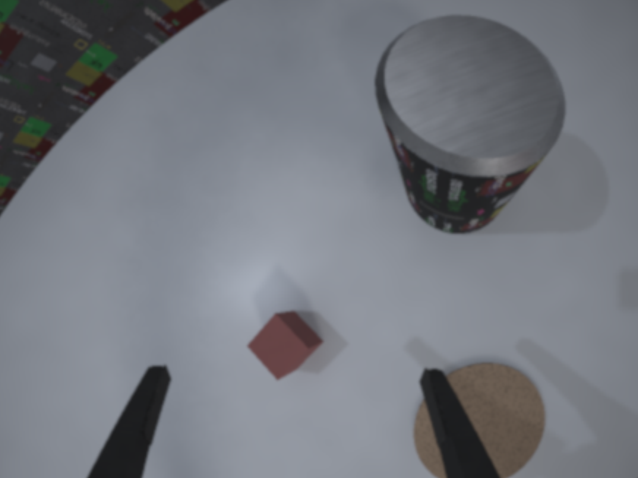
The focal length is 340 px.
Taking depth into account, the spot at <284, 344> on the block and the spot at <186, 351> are 0.11 metres apart.
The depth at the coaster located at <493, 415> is 0.176 metres.
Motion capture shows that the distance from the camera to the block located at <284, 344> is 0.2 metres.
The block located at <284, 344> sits 0.2 metres from the camera.
